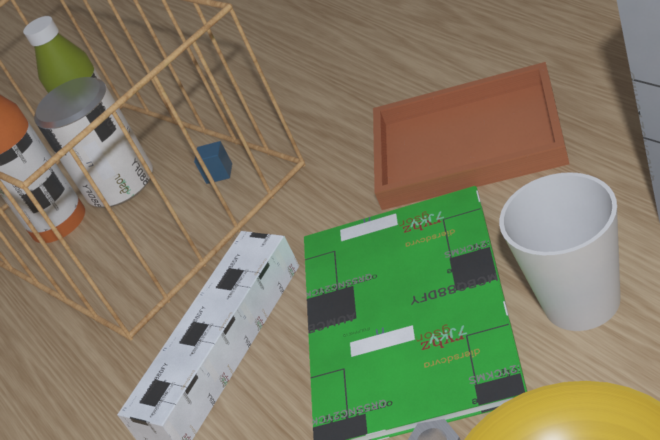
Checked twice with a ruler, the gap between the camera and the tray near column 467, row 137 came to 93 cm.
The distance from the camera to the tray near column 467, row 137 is 93 cm.
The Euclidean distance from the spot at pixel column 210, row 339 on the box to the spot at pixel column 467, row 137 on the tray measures 29.3 cm.
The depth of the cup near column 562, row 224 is 75 cm.
